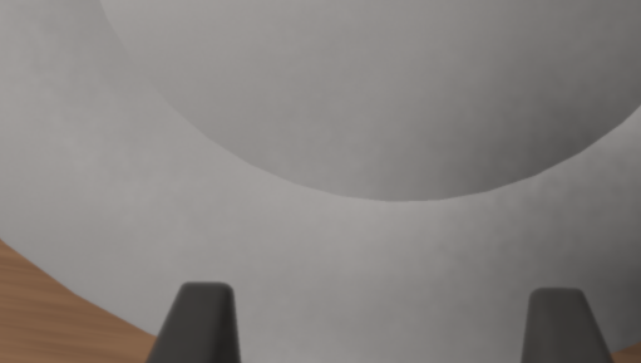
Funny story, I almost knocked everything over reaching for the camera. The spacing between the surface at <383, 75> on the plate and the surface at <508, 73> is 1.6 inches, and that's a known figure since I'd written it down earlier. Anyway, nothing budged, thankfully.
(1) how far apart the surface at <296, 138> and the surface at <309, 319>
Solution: 2.8 inches
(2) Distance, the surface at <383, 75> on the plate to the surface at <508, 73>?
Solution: 1.6 inches
